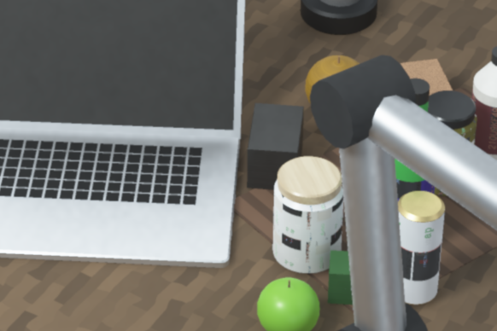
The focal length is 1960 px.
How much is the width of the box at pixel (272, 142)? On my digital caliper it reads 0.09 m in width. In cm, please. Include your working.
True span ≈ 9.0 cm (given)
There's nothing to calculate: the width is 9.0 cm.
